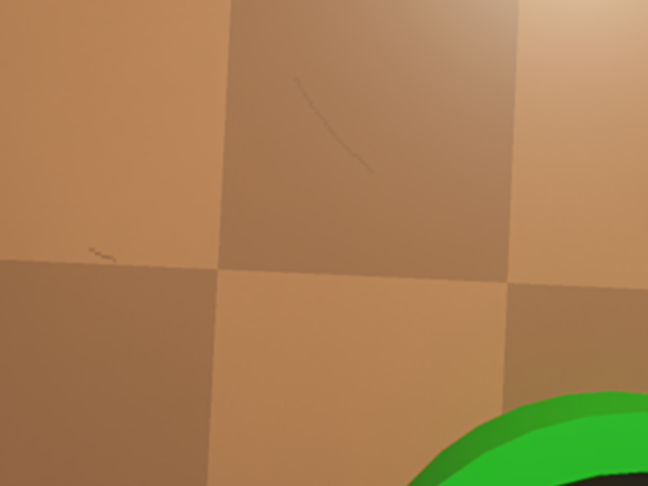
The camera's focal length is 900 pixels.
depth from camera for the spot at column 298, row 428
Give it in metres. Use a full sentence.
The range from the camera to the spot at column 298, row 428 is 0.163 m.
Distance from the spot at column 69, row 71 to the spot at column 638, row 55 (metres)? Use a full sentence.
The straight-line distance between the spot at column 638, row 55 and the spot at column 69, row 71 is 0.103 m.
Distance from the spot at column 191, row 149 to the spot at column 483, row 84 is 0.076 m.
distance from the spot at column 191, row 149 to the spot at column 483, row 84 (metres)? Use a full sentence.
A straight line from the spot at column 191, row 149 to the spot at column 483, row 84 would be 0.076 m long.
